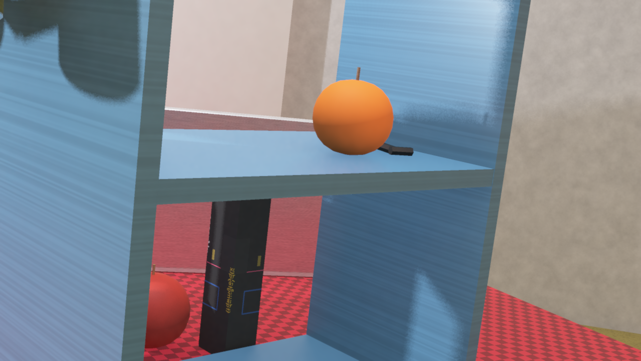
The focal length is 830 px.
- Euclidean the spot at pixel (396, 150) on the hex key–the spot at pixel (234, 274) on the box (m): 0.202
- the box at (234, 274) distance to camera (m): 0.773
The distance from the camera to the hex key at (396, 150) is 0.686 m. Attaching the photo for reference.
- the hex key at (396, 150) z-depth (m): 0.686
